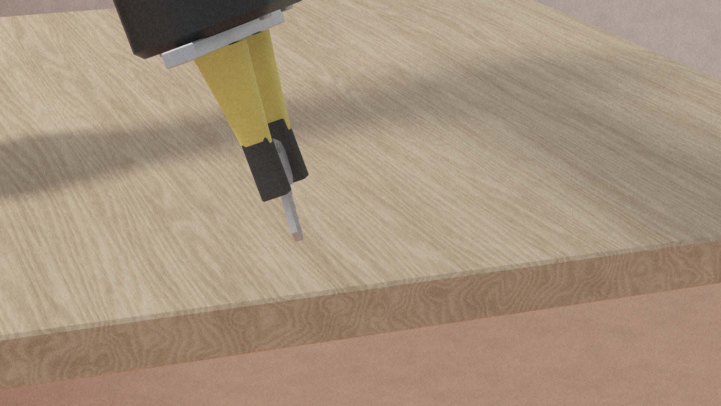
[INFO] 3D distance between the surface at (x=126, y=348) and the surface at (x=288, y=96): 44.1 centimeters.
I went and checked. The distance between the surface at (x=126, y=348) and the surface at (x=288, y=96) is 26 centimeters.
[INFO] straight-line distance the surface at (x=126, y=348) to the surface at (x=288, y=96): 26 centimeters.
